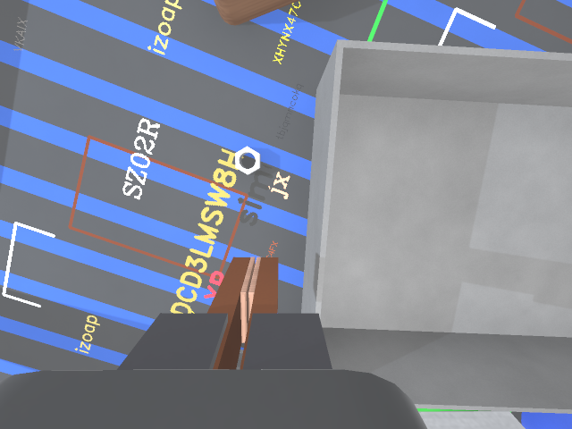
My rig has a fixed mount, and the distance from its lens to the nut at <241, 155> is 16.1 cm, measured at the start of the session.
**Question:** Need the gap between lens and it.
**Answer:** Using the given value, 16.1 cm.

